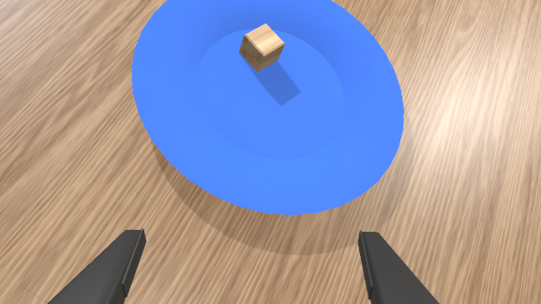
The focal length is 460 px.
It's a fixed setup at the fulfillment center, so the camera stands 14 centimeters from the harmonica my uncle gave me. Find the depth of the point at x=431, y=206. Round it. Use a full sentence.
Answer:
The camera sees the point at x=431, y=206 at a depth of 29 centimeters.
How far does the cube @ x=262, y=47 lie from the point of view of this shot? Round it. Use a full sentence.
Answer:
The cube @ x=262, y=47 has a depth from the camera of 29 centimeters.
